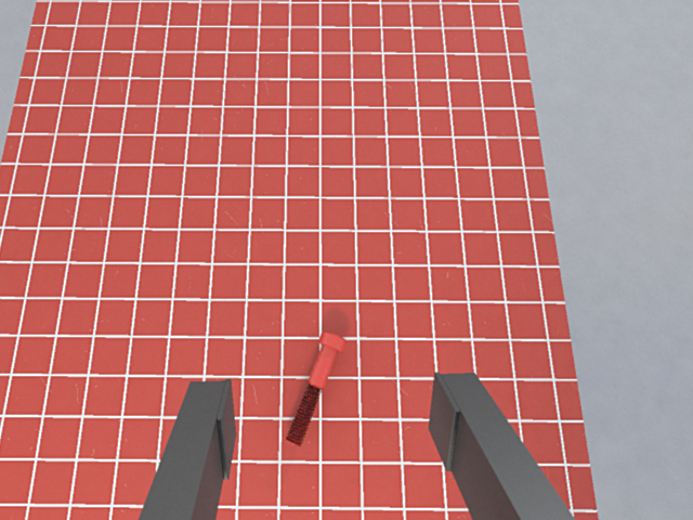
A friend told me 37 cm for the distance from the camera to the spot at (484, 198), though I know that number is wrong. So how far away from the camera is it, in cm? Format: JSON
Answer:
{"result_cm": 43.2}
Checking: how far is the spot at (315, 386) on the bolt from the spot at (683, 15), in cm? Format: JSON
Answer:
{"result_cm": 219.7}
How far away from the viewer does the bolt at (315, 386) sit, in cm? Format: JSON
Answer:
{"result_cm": 34.9}
